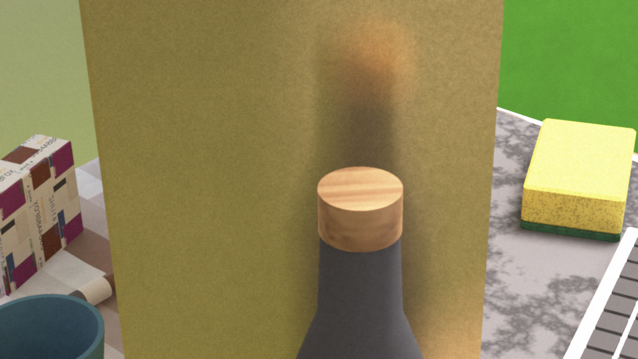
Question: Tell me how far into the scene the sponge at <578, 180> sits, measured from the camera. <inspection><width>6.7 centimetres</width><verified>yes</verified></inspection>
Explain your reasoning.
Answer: True size = 6.7 cm (your figure)
Edges: (528, 171), (628, 186)
Apparent size = √((628 - 528)² + (186 - 171)²) = 101 px
Focal length ≈ 1170 px
Depth = focal length × true size / apparent size = 1170 × 6.7 / 101 = 77.6 cm
